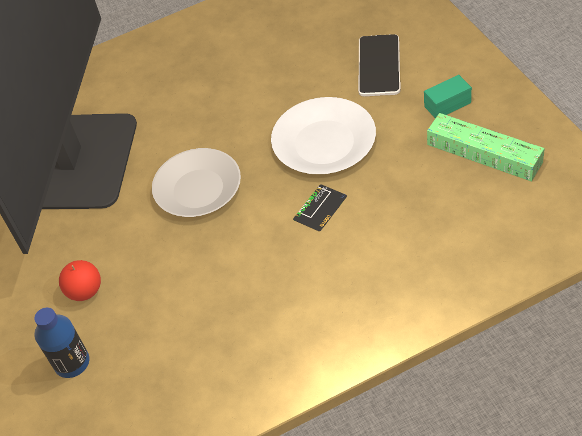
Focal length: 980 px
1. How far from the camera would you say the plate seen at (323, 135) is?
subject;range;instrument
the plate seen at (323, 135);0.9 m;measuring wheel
0.9 m
